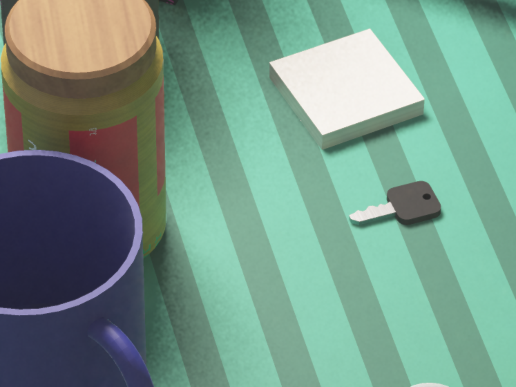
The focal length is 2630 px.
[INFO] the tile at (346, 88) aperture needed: 57 mm
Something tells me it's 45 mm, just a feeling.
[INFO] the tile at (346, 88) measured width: 57 mm
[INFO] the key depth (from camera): 1207 mm
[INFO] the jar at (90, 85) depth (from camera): 1089 mm
